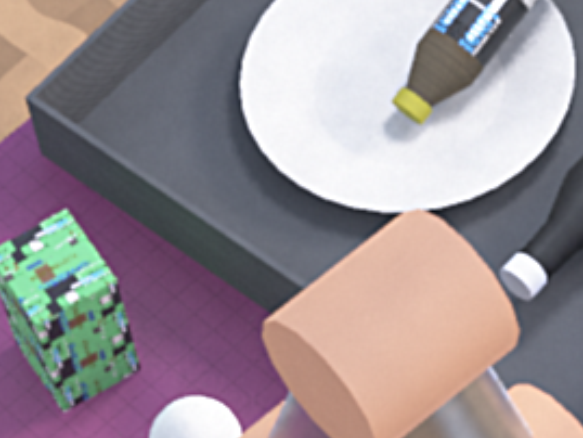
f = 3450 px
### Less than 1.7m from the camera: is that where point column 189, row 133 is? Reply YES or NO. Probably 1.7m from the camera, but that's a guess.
NO

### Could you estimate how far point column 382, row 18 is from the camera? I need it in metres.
2.7

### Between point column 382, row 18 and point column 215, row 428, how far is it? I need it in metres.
0.4

